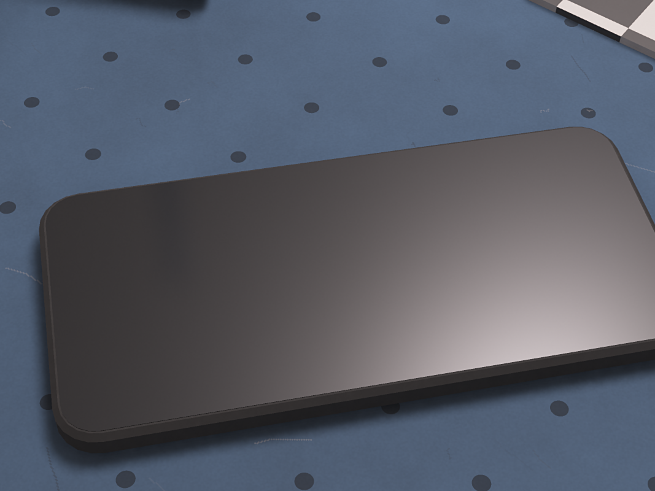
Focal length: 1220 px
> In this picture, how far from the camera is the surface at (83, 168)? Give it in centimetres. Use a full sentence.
The surface at (83, 168) has a depth from the camera of 34.3 cm.
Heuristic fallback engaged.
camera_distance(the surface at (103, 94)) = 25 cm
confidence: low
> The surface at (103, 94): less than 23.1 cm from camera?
No
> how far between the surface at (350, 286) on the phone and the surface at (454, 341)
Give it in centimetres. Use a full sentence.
The distance from the surface at (350, 286) on the phone to the surface at (454, 341) is 3 cm.
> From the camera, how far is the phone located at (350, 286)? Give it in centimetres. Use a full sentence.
Along the camera's viewing axis, the phone located at (350, 286) is 30.8 cm out.
